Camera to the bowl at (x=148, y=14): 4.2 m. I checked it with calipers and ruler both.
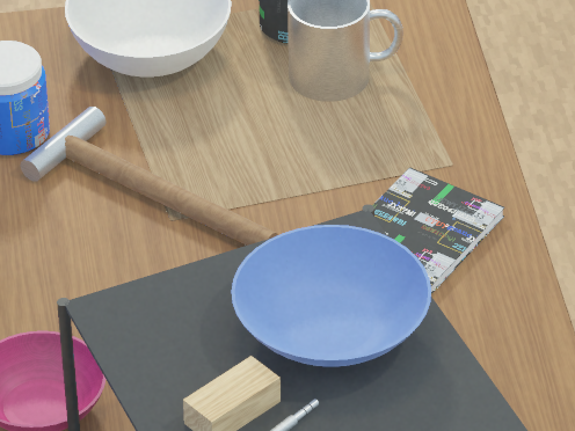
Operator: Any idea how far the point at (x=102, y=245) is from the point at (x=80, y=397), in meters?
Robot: 0.3 m
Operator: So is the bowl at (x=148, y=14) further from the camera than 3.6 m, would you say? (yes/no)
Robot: Yes
